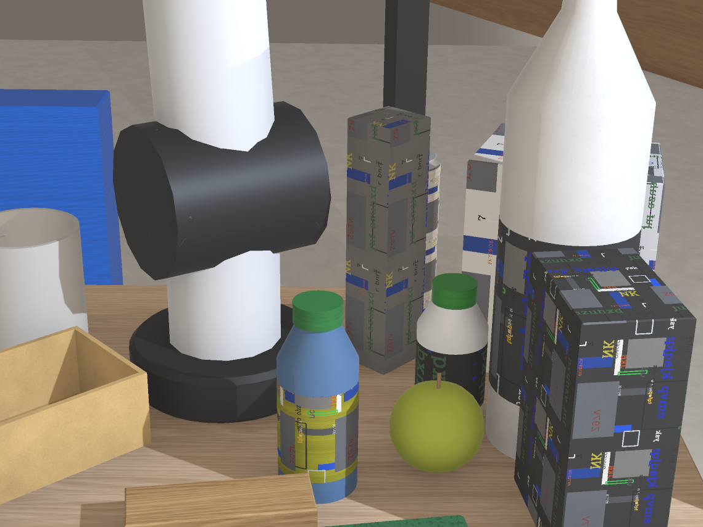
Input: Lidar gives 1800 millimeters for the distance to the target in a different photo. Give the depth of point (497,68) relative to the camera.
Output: 4938 millimeters.
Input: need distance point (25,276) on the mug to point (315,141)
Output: 216 millimeters.
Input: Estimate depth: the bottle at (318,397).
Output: 705 millimeters.
